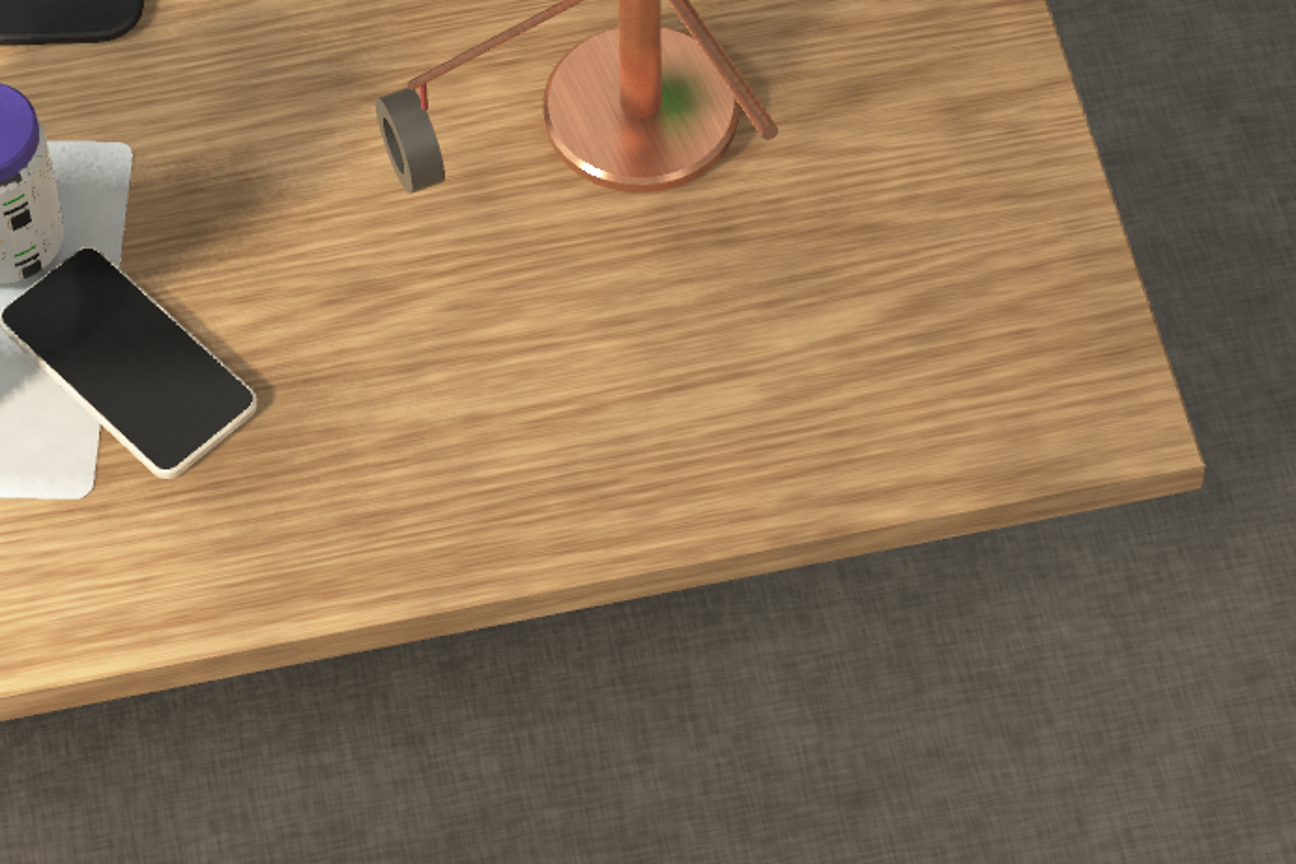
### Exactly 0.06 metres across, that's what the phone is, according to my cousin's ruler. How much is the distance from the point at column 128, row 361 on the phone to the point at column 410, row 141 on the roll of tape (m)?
0.18

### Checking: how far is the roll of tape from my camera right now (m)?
1.97

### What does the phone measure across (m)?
0.06

